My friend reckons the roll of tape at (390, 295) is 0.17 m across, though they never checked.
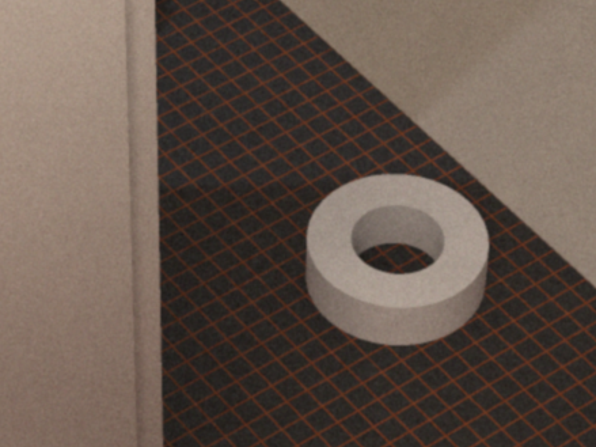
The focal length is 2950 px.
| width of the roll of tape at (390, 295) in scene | 0.061 m |
